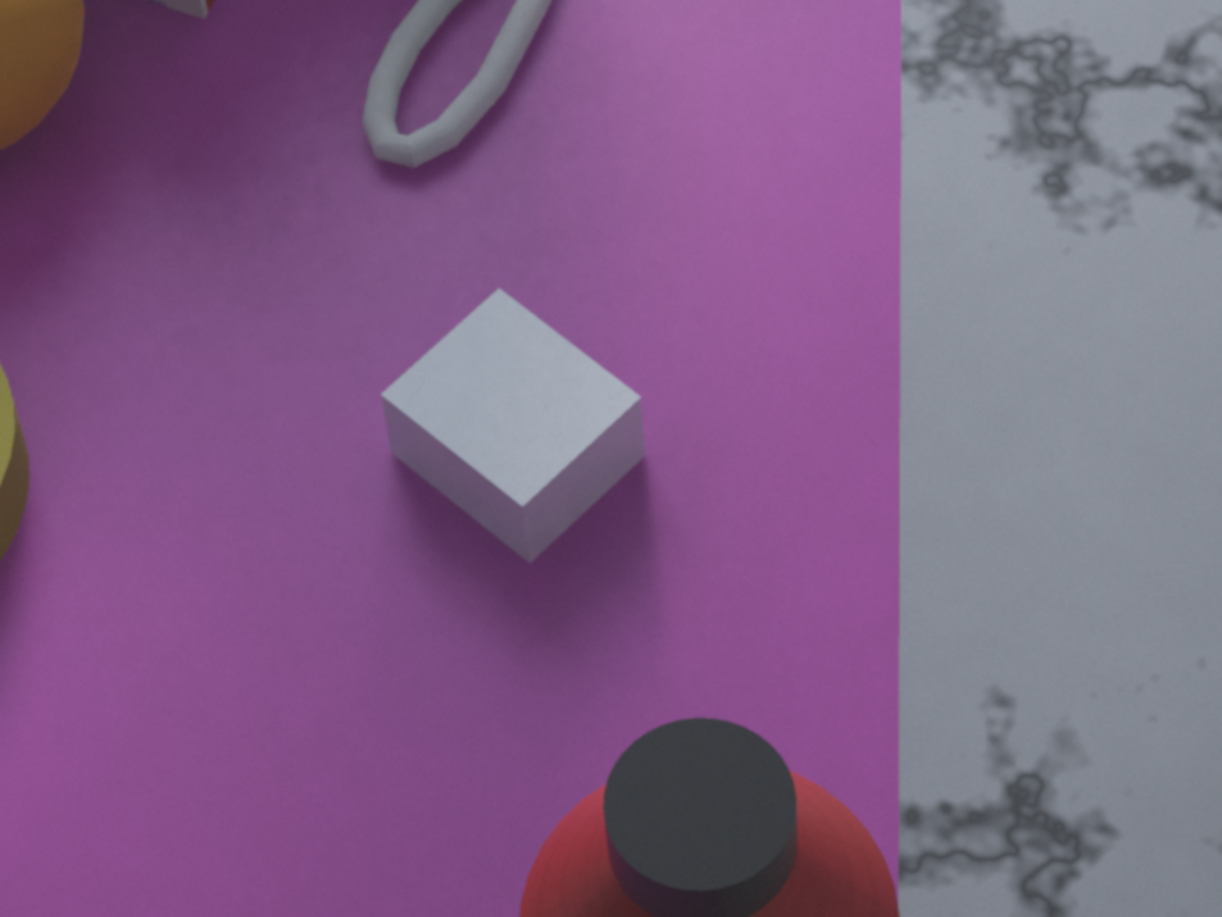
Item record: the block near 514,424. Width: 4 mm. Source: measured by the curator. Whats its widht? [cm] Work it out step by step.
4 mm can't be right, so I'll go by the picture.
Depth ≈ 89.9 cm
Opposite edges: (427, 353), (602, 494)
Apparent size = √((602 - 427)² + (494 - 353)²) = 225 px
Focal length ≈ 4590 px
Physical size = depth × apparent size / focal length = 89.9 × 225 / 4590 = 4.4 cm
